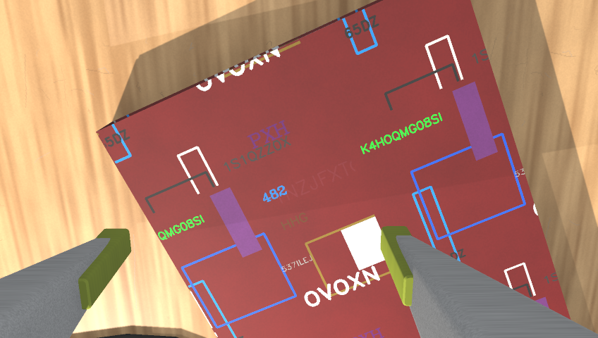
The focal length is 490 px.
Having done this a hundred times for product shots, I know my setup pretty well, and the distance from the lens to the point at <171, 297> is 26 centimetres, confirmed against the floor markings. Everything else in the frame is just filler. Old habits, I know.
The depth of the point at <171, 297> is 26 centimetres.
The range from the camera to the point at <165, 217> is 22 centimetres.
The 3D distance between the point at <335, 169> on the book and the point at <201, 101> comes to 7 centimetres.
